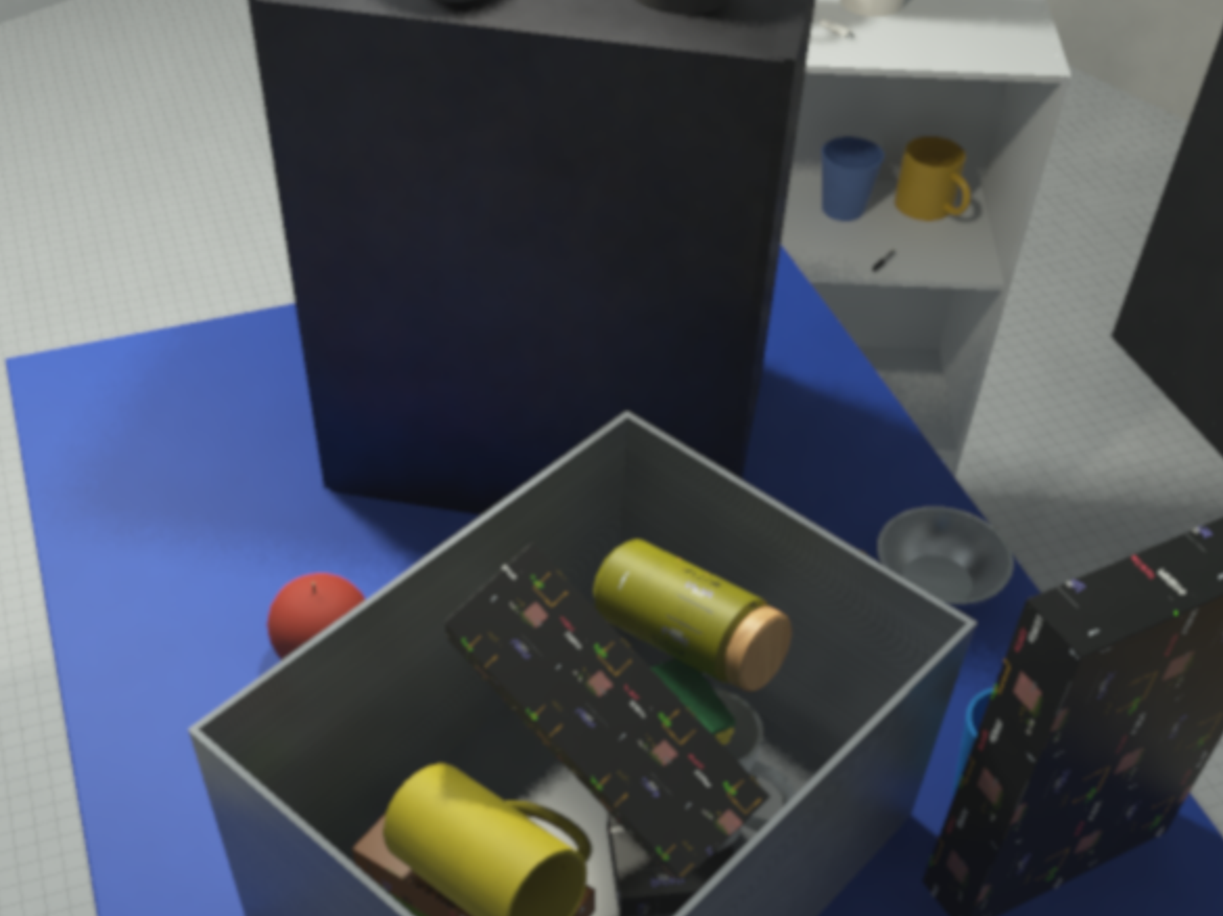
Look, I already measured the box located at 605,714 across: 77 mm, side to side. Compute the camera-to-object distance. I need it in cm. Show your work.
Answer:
Real size = 7.7 cm (given)
Edge pixels: (558, 756), (651, 669)
Size in the image = sqrt((651 - 558)^2 + (756 - 669)^2) = 127 px
Focal length: about 1480 px
Depth = focal length * real size / size in the image = 1480 * 7.7 / 127 = 89.7 cm
